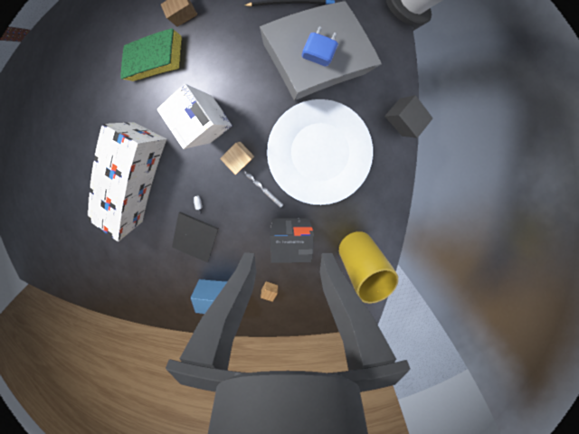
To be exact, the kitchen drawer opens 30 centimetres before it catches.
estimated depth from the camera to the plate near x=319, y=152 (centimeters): 31.1
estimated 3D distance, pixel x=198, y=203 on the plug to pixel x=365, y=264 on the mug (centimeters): 28
